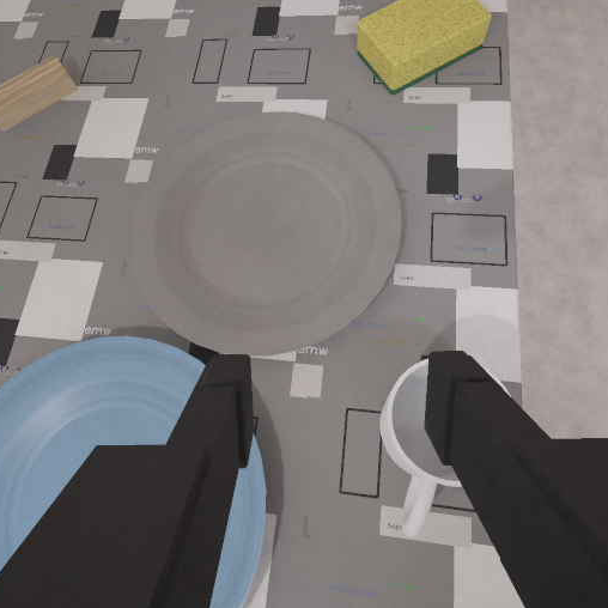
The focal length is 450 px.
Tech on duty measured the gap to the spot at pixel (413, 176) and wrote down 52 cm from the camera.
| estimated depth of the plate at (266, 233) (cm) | 51 |
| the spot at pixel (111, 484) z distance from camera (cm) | 8.5 |
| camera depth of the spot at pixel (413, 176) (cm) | 52 |
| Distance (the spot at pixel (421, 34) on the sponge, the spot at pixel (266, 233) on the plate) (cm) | 30 |
